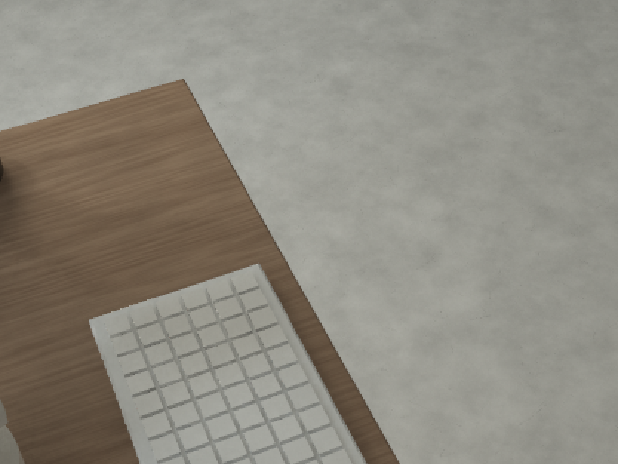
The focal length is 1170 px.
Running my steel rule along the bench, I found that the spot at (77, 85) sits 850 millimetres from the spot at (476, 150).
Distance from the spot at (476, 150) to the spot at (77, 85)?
850 millimetres.
